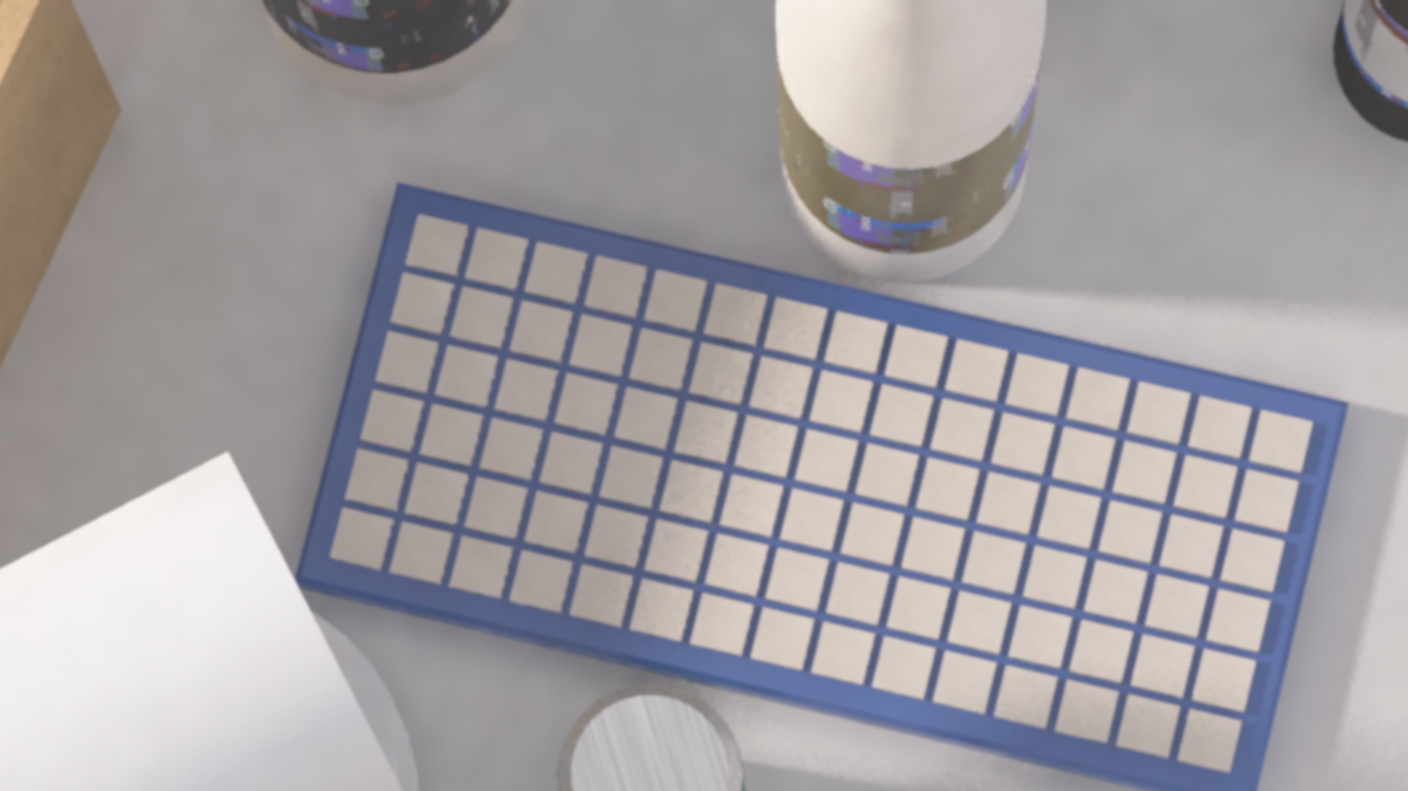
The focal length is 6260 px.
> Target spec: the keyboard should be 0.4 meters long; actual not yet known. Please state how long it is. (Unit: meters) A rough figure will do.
0.3 meters
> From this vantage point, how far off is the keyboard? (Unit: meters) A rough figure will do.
1.9 meters
